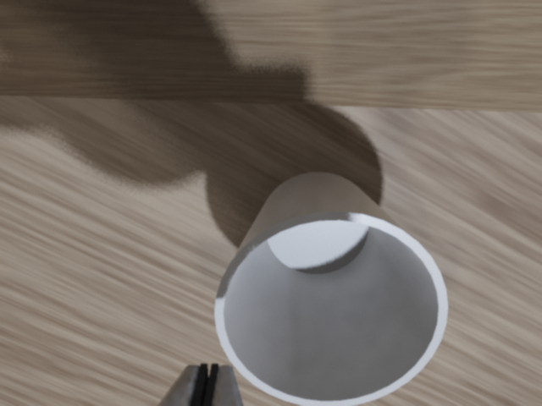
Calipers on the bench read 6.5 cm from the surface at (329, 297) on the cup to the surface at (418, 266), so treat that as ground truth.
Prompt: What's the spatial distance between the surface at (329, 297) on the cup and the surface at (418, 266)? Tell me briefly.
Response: It comes to 6.5 cm.

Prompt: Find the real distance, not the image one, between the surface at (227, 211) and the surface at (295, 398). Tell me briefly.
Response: I get 9.3 cm.

